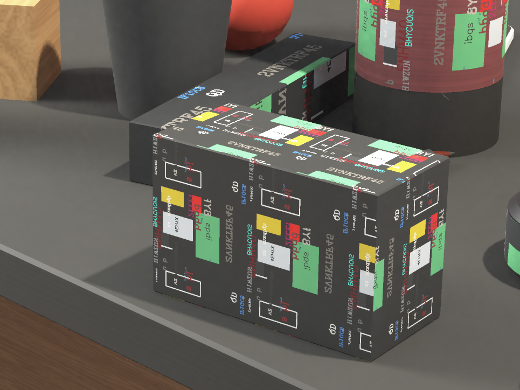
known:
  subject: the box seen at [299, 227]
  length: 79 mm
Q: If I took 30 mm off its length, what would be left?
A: 49 mm
